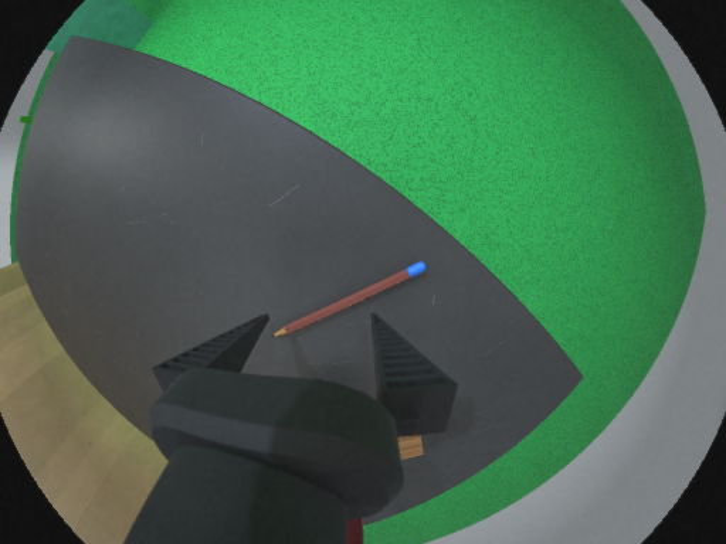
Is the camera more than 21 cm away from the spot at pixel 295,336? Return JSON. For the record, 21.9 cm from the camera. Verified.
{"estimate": true}

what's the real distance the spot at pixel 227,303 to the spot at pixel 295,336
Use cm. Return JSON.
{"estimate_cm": 7.4}

